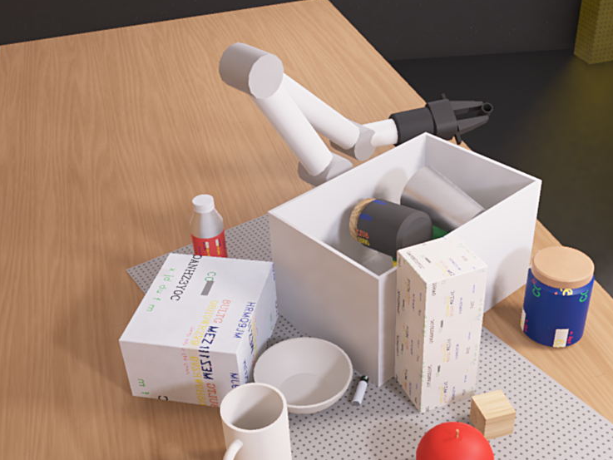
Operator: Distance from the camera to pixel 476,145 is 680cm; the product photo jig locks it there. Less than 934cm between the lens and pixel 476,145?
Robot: yes
